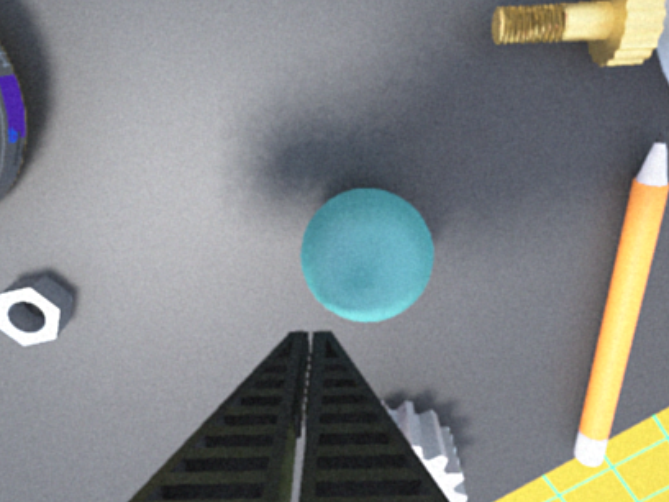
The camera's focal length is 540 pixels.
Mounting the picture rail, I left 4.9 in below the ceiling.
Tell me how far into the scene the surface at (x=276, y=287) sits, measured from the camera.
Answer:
Approximately 7.5 in.
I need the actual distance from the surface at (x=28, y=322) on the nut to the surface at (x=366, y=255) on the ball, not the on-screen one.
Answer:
Approximately 4.9 in.
